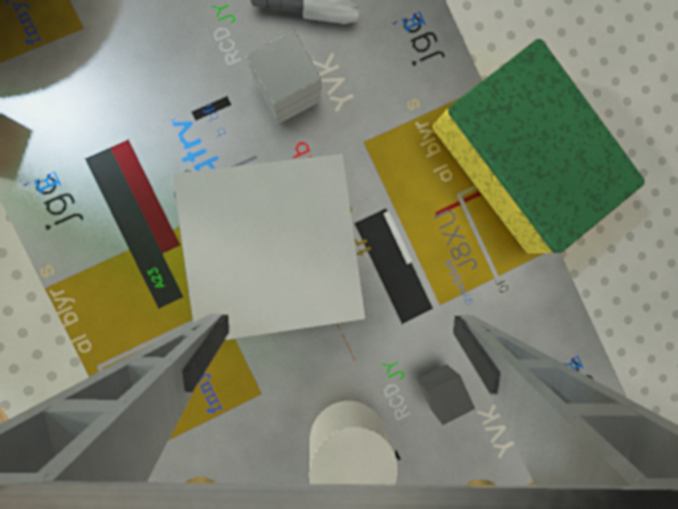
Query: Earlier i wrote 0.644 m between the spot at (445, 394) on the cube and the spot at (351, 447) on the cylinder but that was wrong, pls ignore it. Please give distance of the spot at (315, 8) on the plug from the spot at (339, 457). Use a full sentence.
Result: Between the spot at (315, 8) on the plug and the spot at (339, 457), the distance is 0.239 m.
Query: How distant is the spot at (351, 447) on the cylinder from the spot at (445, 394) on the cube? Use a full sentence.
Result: Taking depth into account, the spot at (445, 394) on the cube and the spot at (351, 447) on the cylinder are 0.058 m apart.
